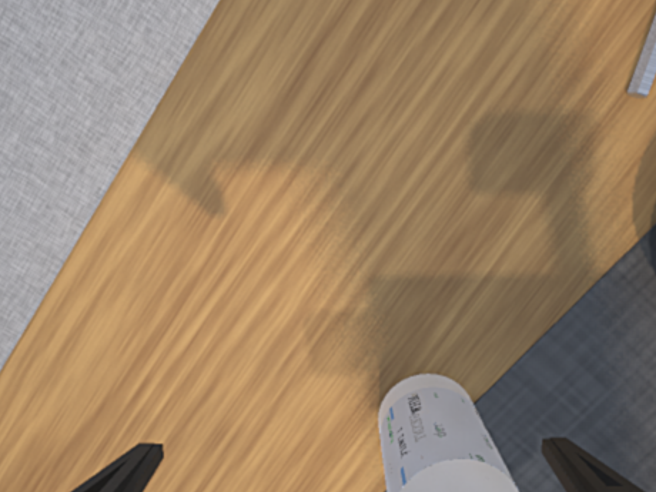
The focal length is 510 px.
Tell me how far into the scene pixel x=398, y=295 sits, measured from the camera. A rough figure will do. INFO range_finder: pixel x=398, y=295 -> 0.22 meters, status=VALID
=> The camera is 0.22 meters from pixel x=398, y=295.
